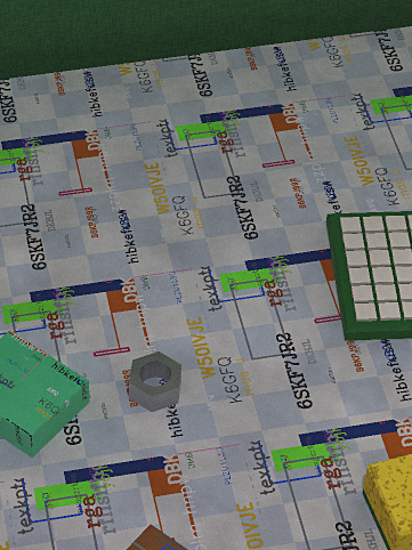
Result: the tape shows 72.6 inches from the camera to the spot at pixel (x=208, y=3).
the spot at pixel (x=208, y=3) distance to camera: 72.6 inches
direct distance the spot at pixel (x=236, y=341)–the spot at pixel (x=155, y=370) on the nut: 3.7 inches
